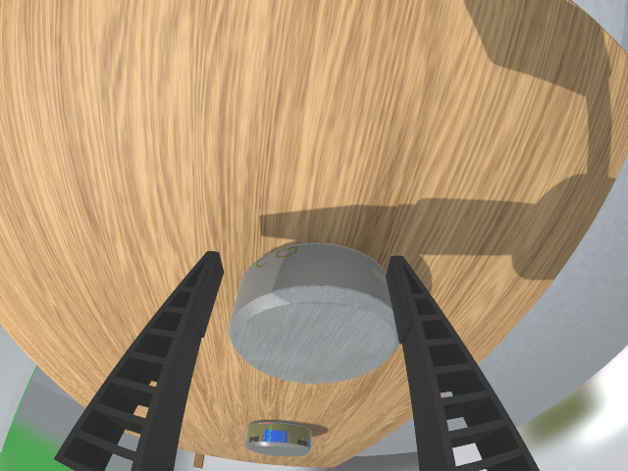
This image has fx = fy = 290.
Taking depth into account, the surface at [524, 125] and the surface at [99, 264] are 242 mm apart.
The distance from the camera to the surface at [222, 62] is 88 mm.
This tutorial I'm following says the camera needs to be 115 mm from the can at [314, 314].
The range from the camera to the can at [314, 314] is 114 mm.
